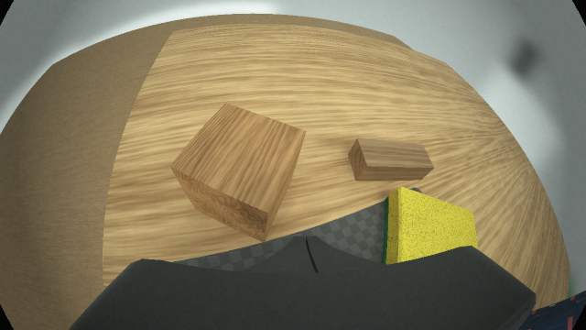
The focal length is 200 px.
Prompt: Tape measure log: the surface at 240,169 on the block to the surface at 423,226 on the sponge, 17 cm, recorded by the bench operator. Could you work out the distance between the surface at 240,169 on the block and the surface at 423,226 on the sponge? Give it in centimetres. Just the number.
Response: 17

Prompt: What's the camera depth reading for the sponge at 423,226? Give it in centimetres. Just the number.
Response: 15.8

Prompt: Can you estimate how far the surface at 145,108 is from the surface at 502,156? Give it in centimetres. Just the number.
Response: 81.9

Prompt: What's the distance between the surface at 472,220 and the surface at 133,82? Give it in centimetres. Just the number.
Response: 275.8

